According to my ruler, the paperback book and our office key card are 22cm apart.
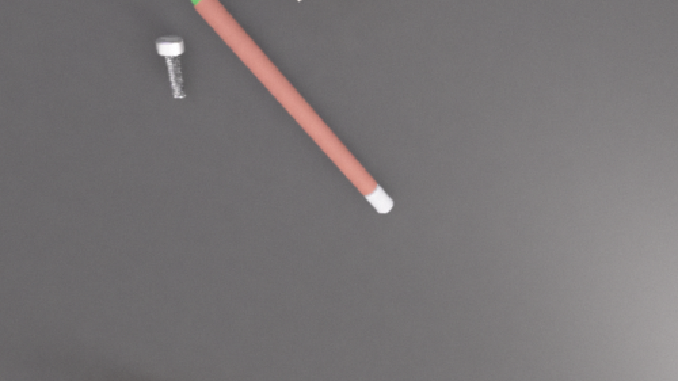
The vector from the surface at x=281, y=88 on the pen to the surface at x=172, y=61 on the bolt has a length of 4cm.
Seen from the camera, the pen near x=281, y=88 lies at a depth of 20cm.
